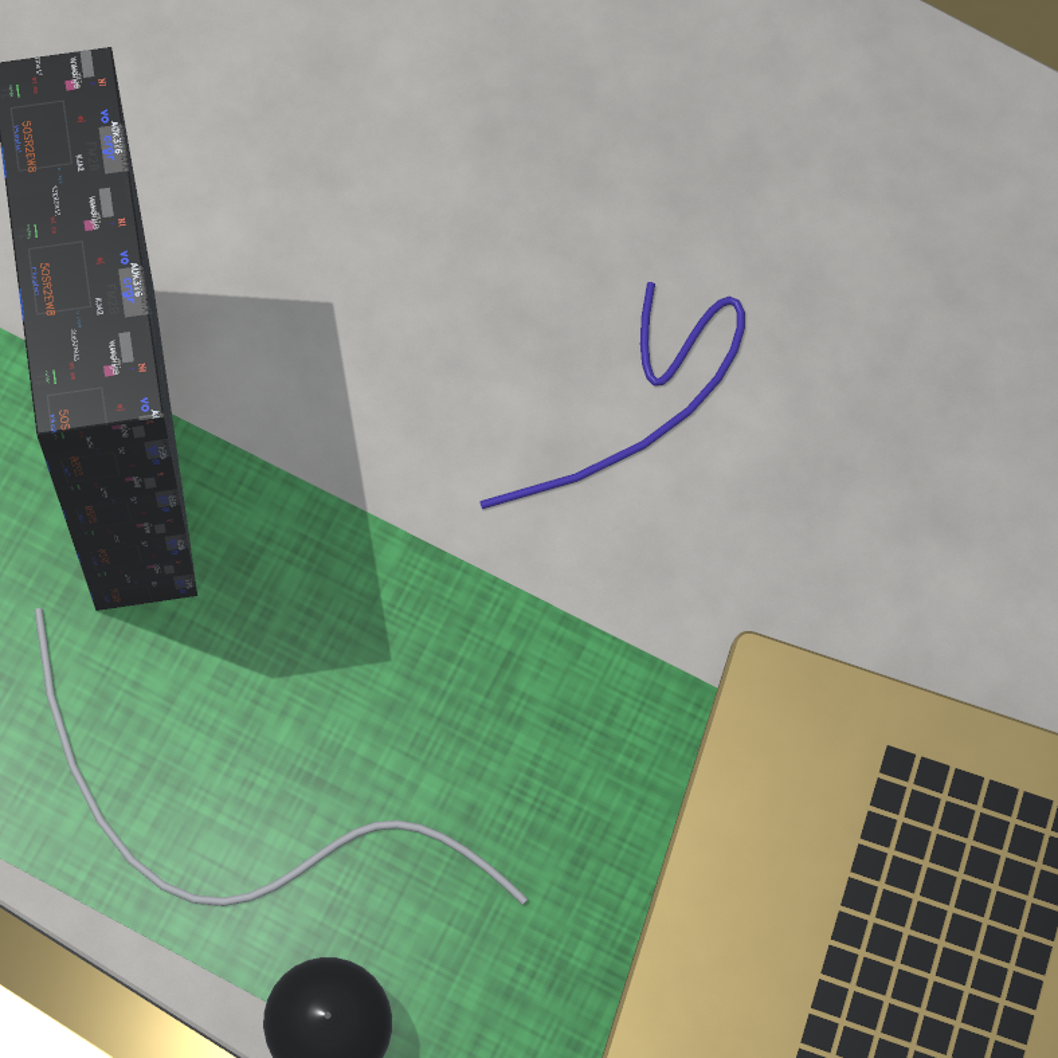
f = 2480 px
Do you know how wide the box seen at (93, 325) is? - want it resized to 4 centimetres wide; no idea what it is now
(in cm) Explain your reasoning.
Depth ≈ 111.7 cm
Endpoints: (25, 339), (157, 320)
Apparent size = √((157 - 25)² + (339 - 320)²) = 133 px
Physical size = depth × apparent size / focal length = 111.7 × 133 / 2480 = 6.0 cm
